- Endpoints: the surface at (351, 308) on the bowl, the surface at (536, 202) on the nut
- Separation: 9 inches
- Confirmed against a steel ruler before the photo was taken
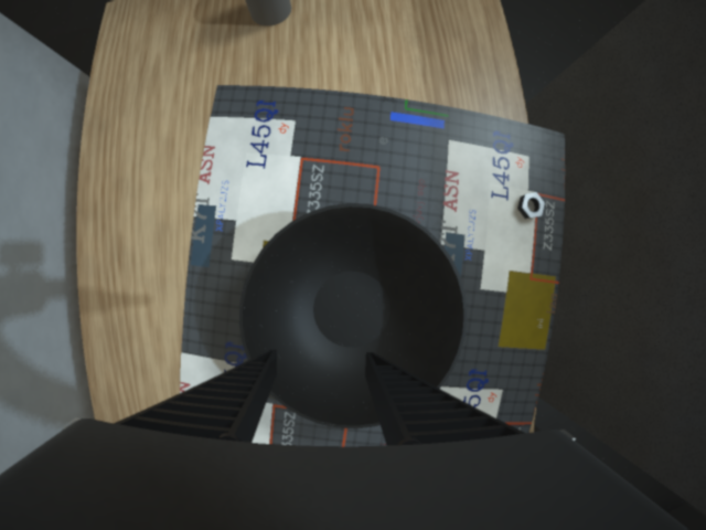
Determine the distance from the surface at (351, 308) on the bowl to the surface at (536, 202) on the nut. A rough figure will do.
A string stretched from the surface at (351, 308) on the bowl to the surface at (536, 202) on the nut would measure 9 inches.
